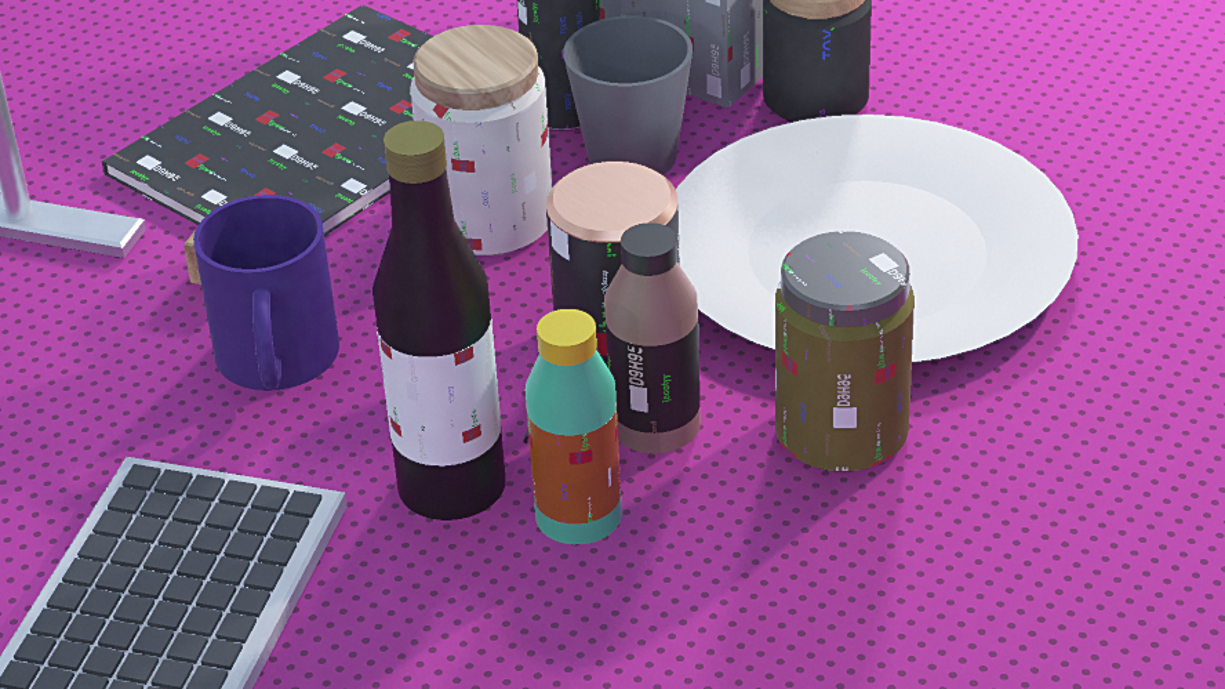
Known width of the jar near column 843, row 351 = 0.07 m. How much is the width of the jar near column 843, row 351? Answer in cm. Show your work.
Physical span ≈ 7.0 cm, as given
There's nothing to calculate: the width is 7.0 cm.
